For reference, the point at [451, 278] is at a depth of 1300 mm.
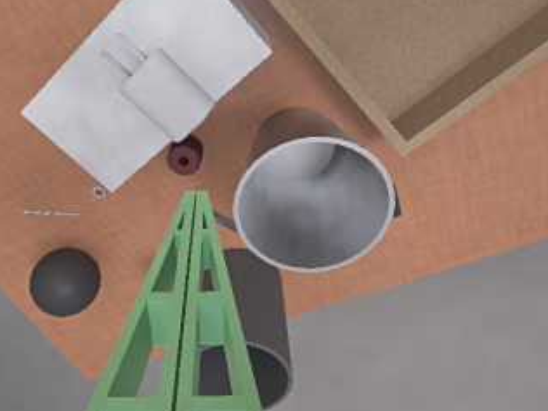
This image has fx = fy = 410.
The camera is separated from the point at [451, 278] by 1300 mm.
